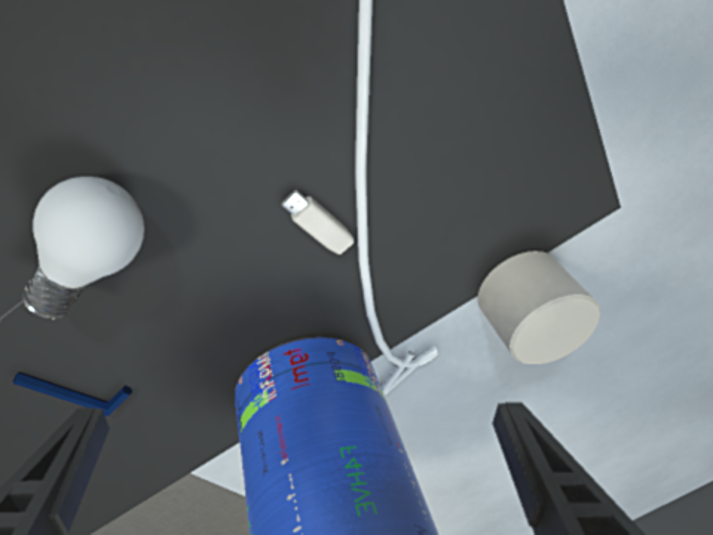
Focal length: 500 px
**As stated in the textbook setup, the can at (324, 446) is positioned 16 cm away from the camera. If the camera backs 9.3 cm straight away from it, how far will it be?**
That comes to 25.3 cm.

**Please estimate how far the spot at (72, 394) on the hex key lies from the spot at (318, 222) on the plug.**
The spot at (72, 394) on the hex key and the spot at (318, 222) on the plug are 11.5 cm apart.

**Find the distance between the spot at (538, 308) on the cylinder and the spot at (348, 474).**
Taking depth into account, the spot at (538, 308) on the cylinder and the spot at (348, 474) are 8.8 cm apart.

